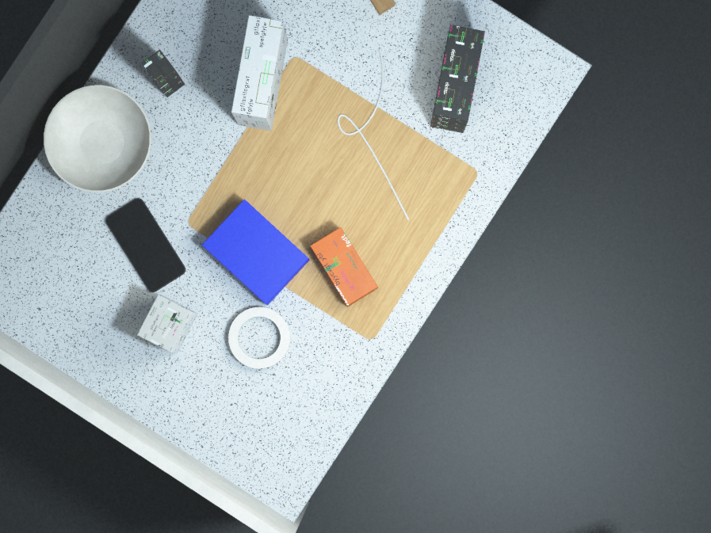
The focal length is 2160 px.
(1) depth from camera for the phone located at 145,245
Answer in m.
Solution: 3.86 m
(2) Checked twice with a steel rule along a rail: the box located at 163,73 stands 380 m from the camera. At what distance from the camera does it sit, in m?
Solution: That 380 m doesn't fit this picture. I'd estimate 3.69 m.
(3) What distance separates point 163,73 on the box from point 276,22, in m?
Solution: 0.21 m
